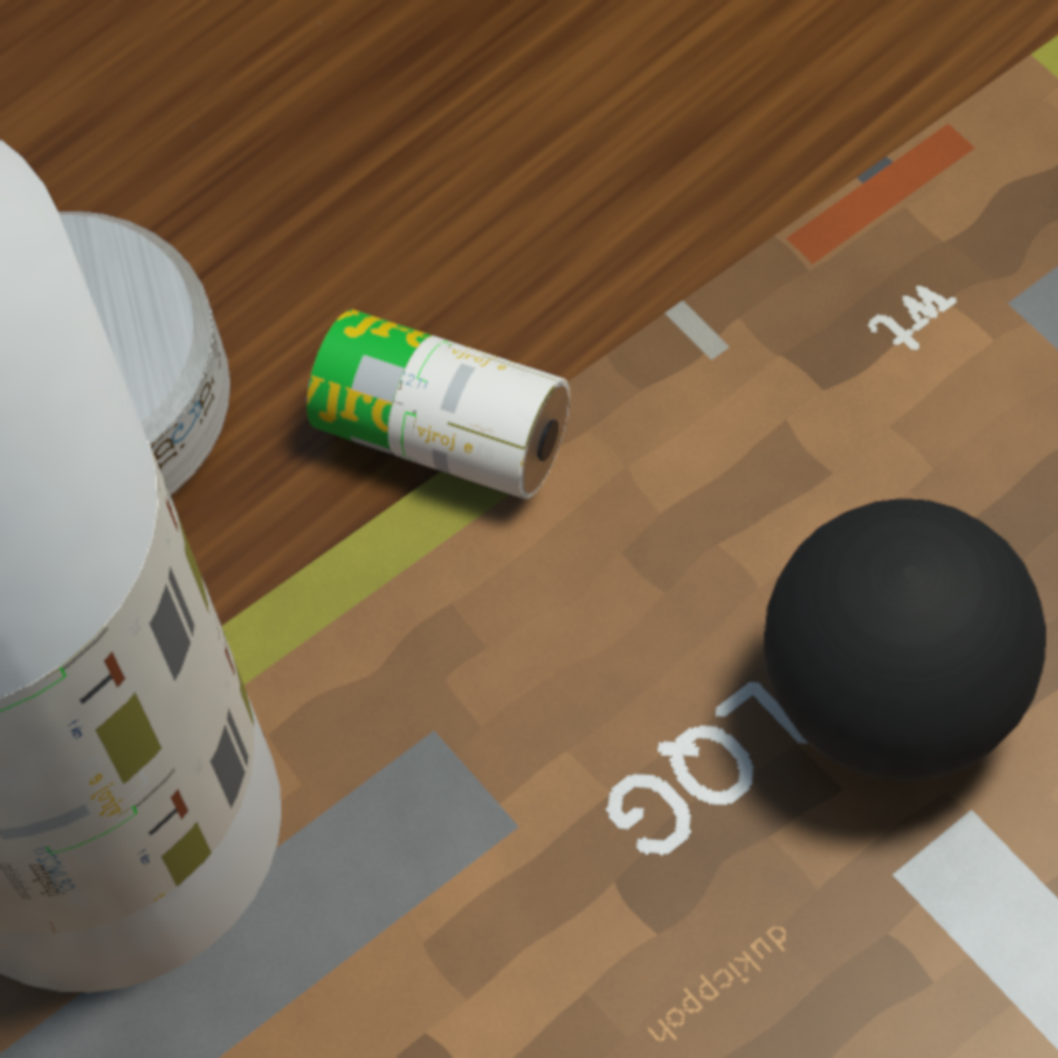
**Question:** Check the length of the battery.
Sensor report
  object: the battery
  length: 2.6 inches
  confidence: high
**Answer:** 2.6 inches

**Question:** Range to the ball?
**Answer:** Roughly 24.4 inches

